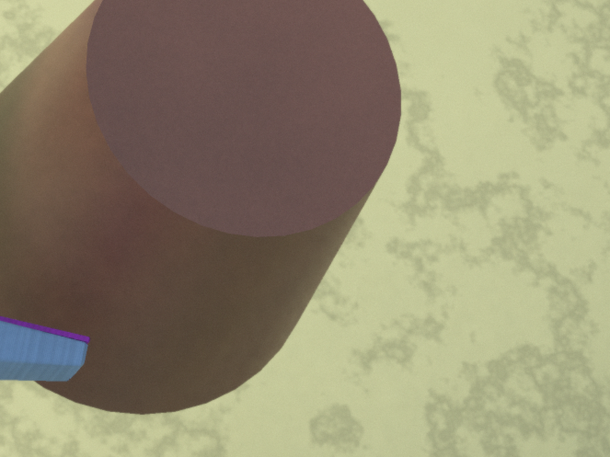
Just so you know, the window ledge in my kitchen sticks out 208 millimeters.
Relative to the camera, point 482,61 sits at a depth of 815 millimeters.
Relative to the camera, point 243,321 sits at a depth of 365 millimeters.
